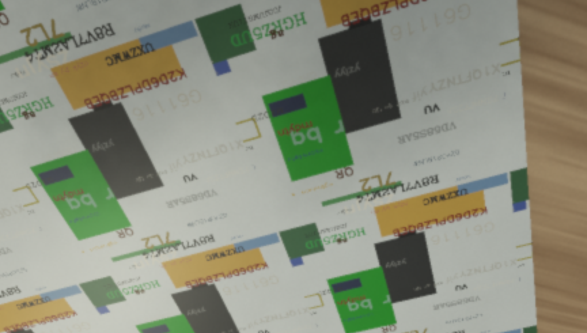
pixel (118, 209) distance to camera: 0.137 m.
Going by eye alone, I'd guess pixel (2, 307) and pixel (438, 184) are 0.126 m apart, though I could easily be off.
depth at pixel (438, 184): 0.14 m.
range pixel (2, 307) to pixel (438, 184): 0.128 m.
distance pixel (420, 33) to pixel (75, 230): 0.098 m.
